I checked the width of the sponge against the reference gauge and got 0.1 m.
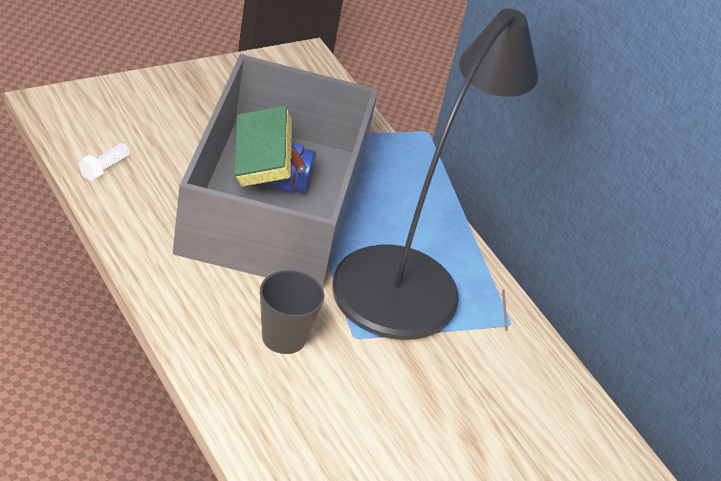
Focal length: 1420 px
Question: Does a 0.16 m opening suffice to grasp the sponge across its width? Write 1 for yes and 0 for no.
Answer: 1

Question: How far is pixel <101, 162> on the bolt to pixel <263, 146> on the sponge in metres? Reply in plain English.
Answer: Straight line: 0.29 m.

